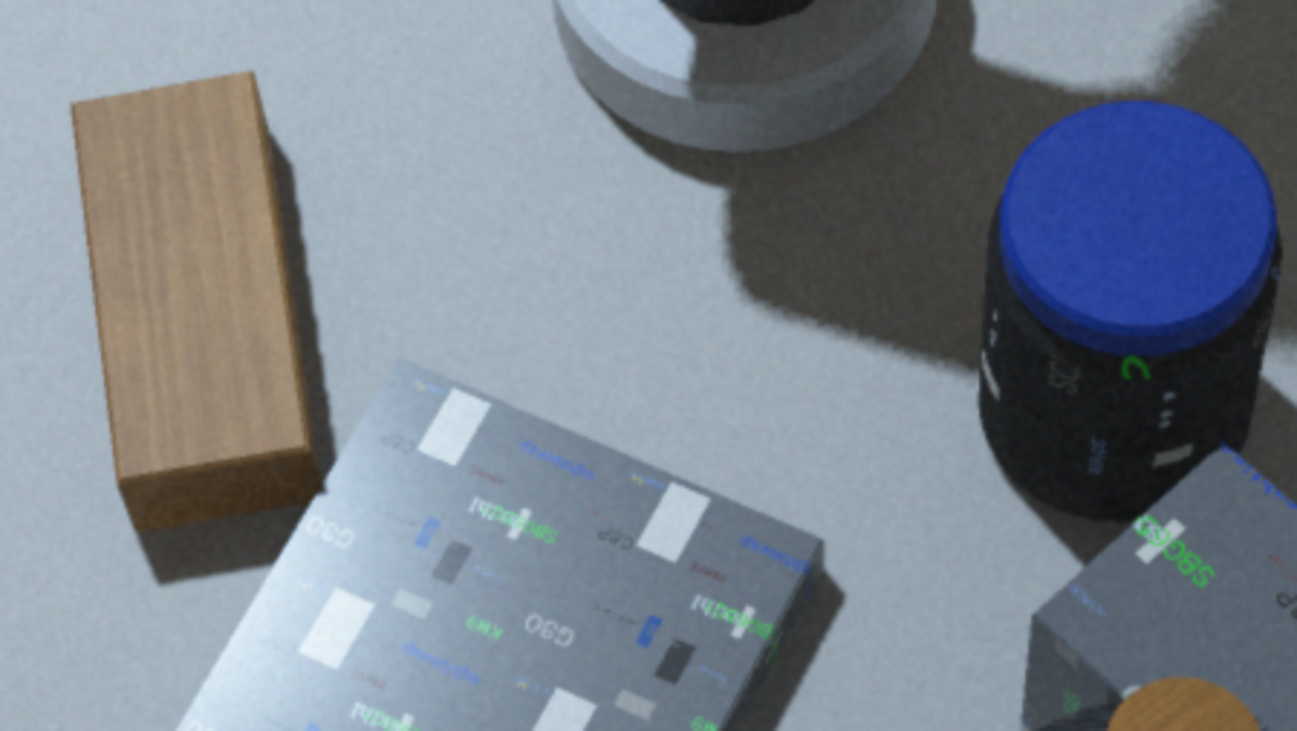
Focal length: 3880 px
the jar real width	7.6 cm
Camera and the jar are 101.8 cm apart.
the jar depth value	101.8 cm
